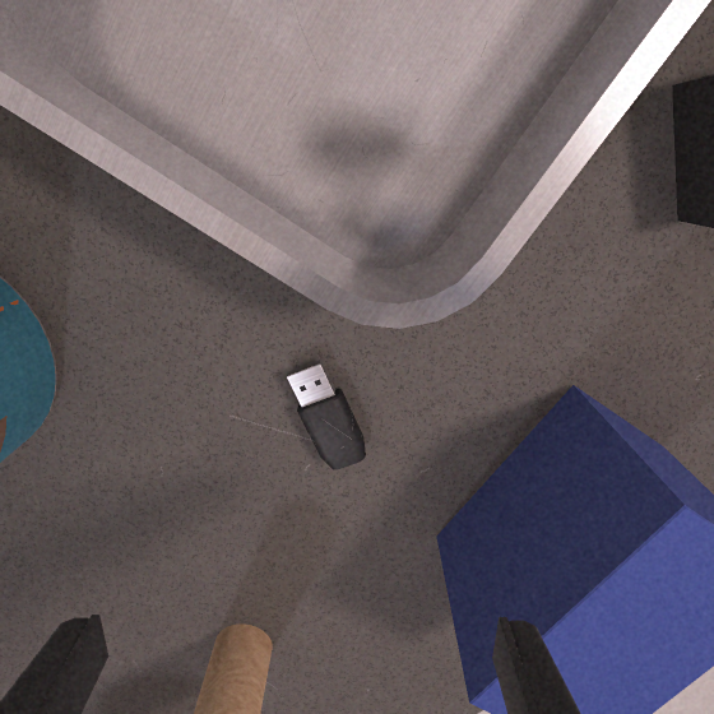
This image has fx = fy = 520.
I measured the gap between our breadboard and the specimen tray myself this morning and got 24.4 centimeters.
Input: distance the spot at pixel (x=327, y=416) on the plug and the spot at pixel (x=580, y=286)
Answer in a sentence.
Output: The spot at pixel (x=327, y=416) on the plug and the spot at pixel (x=580, y=286) are 8.9 centimeters apart.
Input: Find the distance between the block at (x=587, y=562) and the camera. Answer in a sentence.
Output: The distance from the camera to the block at (x=587, y=562) is 12.8 centimeters.
